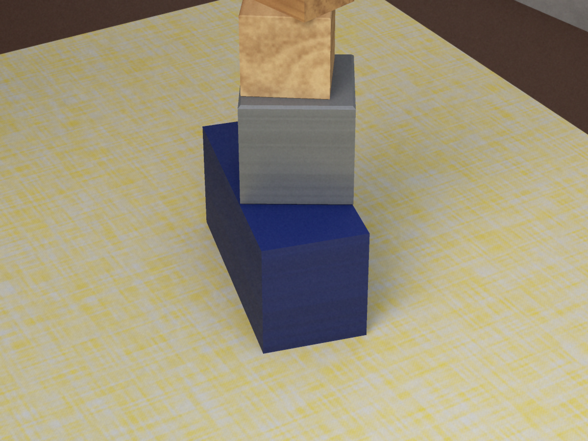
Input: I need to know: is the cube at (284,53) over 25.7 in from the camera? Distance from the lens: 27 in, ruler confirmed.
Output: Yep.
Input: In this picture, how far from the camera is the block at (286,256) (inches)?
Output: 27.4 in.
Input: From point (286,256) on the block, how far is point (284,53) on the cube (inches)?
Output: 3.8 in.
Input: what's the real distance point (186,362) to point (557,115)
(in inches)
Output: 13 in.
